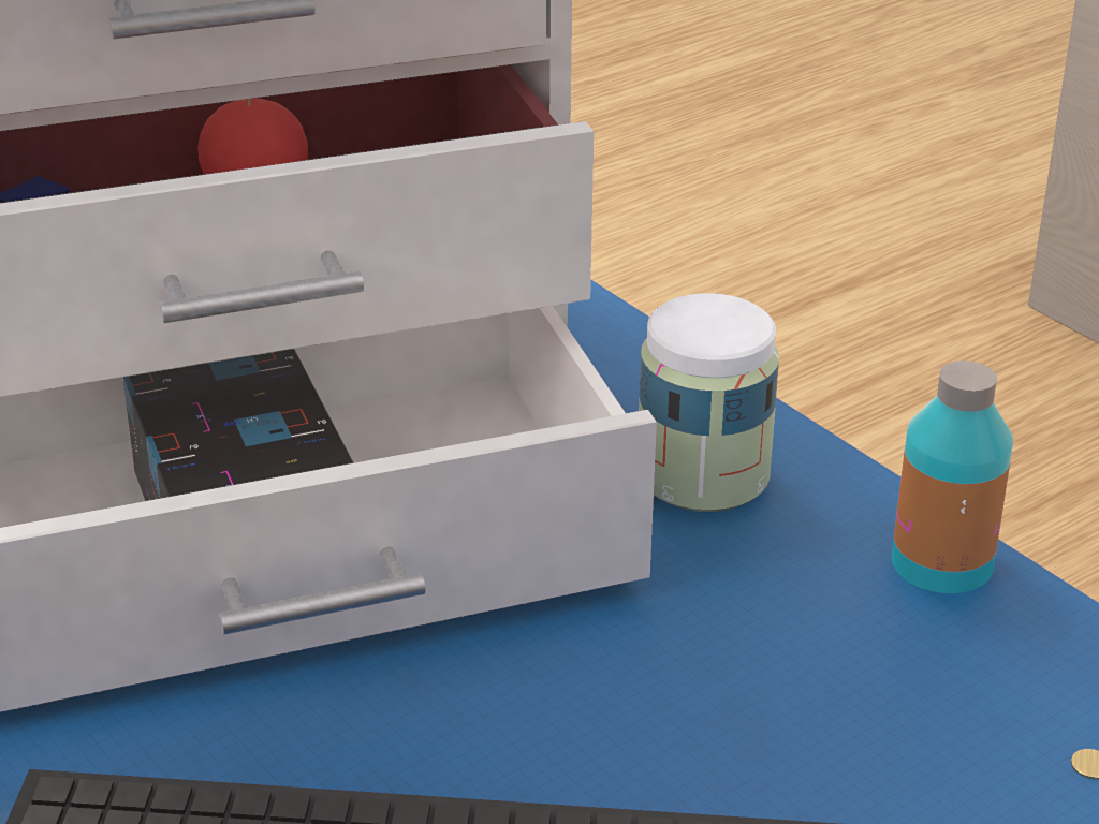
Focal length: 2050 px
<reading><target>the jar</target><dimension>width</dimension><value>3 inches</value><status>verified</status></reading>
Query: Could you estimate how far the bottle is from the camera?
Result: 42.6 inches
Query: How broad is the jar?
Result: 3 inches
